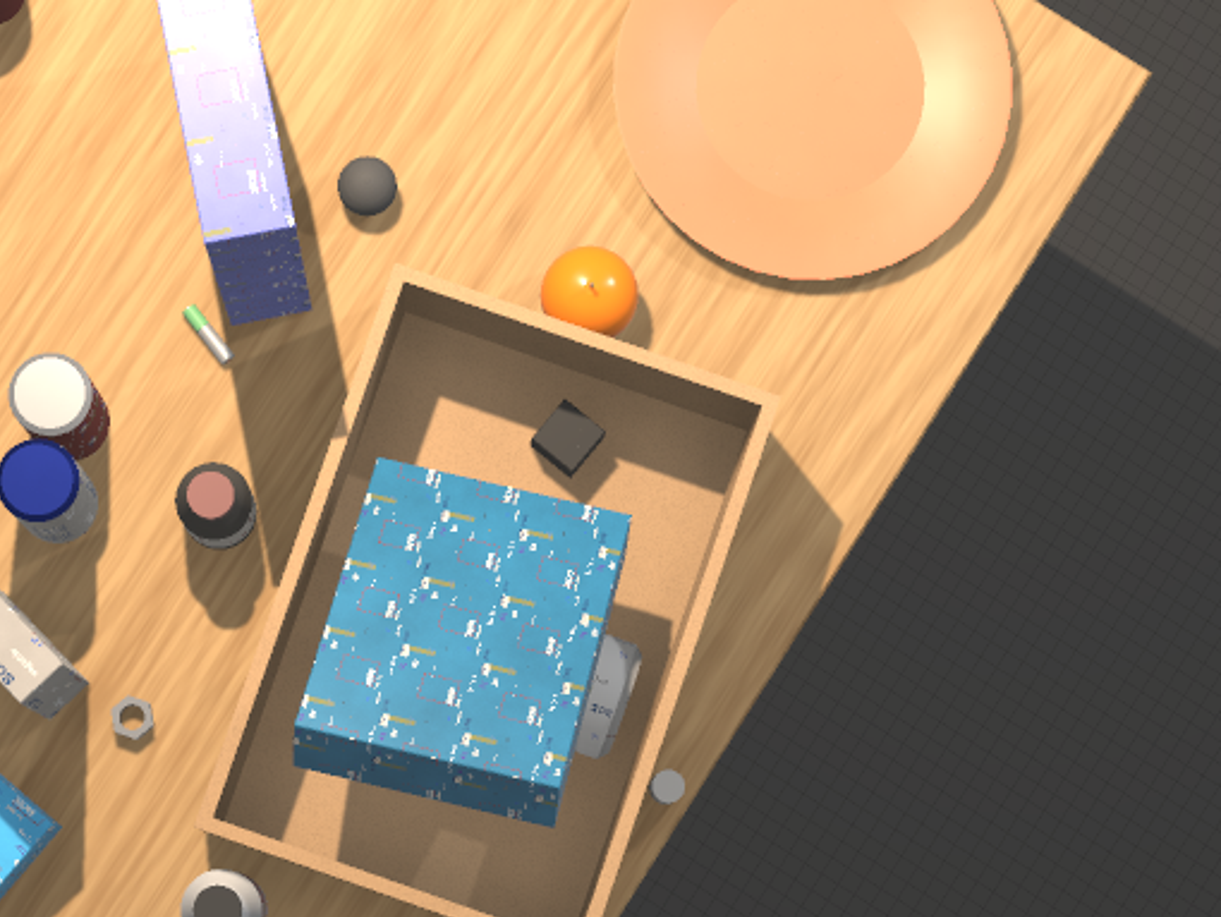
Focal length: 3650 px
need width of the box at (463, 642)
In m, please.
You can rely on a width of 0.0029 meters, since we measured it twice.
0.0029 meters can't be right. It looks like about 0.17 meters.
